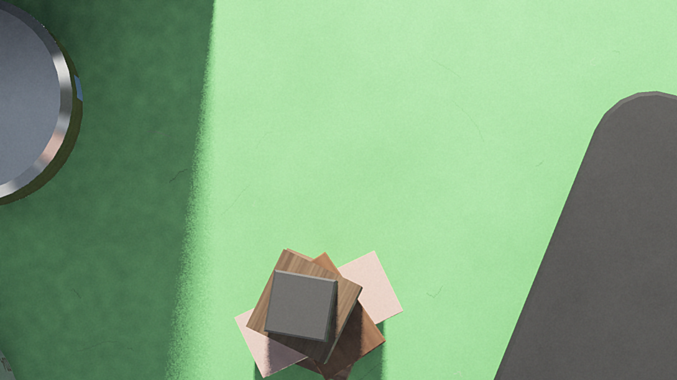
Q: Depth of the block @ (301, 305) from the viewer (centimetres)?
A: Approx. 65.9 centimeters
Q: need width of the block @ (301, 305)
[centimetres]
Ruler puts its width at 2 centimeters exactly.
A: 2 centimeters
